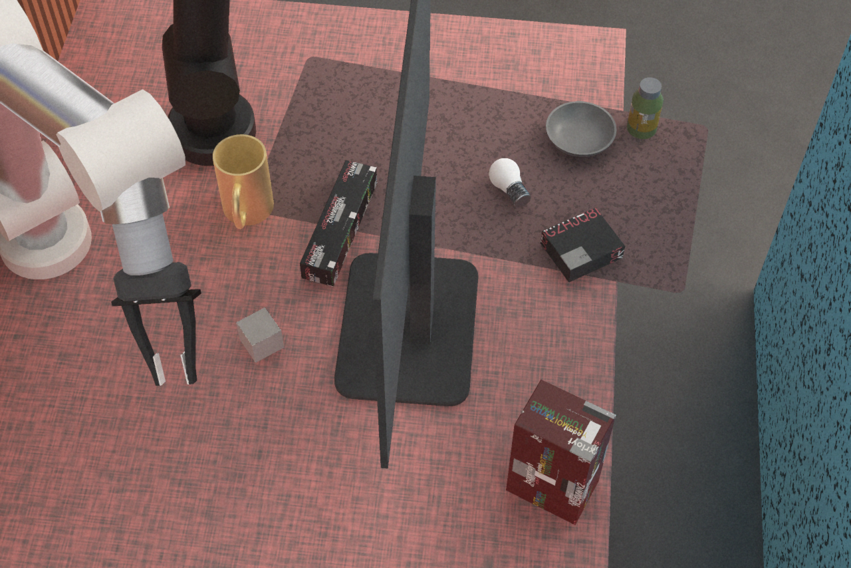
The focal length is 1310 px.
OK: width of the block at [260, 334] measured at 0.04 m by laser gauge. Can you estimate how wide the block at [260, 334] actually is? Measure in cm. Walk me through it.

Actual size = 4.0 cm (as stated)
Answer: 4.0 cm
